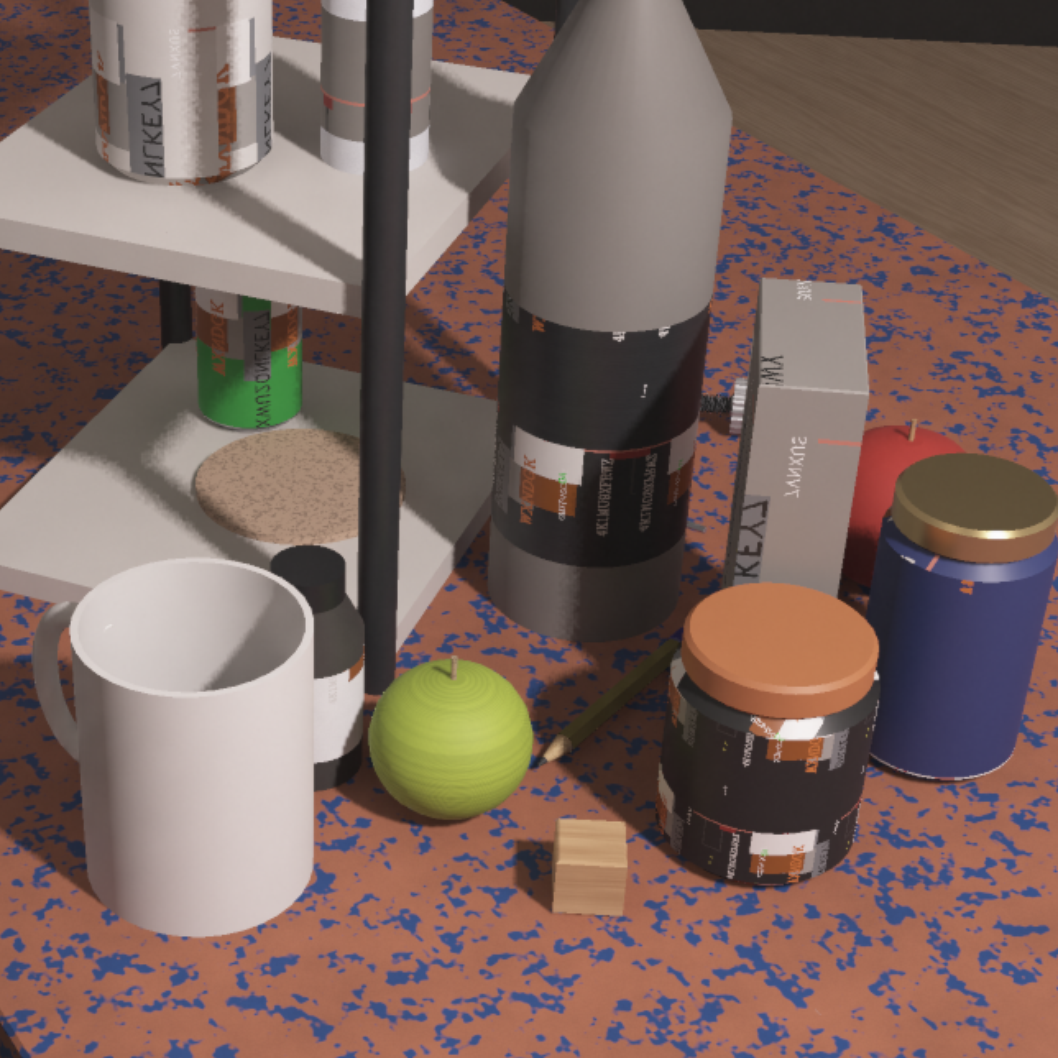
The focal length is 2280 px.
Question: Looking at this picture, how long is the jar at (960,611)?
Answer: 13.3 cm

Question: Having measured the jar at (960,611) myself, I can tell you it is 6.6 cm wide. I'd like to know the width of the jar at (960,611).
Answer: 6.6 cm

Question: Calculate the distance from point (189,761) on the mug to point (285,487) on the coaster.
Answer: 30.8 cm

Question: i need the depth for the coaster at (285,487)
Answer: 110.2 cm

